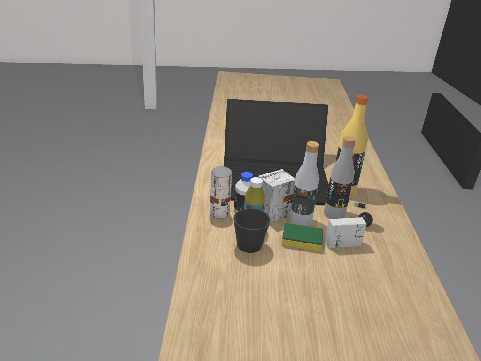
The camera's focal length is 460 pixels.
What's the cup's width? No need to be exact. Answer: ~8 cm
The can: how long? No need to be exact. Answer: ~14 cm
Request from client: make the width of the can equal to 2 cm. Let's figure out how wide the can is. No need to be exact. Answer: ~5 cm
